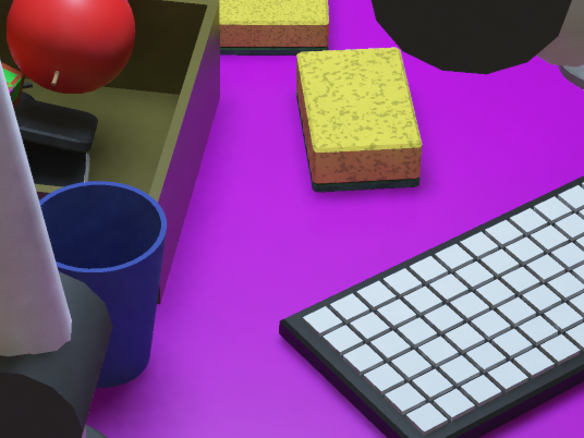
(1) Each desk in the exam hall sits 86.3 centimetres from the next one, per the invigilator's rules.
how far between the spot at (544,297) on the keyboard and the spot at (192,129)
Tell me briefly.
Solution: That's roughly 23.6 centimetres.
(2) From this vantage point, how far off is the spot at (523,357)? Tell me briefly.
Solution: 132.4 centimetres or so.
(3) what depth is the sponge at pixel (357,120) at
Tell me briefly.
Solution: It's 145.9 centimetres away.
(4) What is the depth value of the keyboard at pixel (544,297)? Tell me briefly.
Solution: Roughly 136.2 centimetres.
